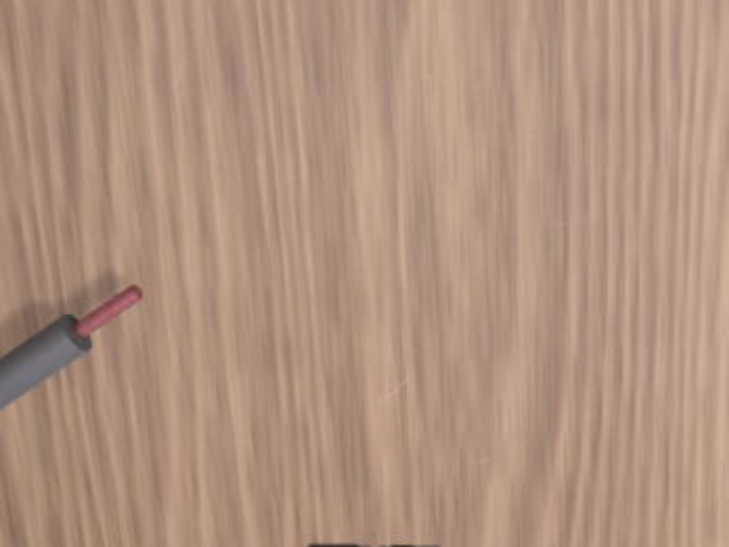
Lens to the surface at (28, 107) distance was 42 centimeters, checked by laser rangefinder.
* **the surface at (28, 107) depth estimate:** 42 centimeters
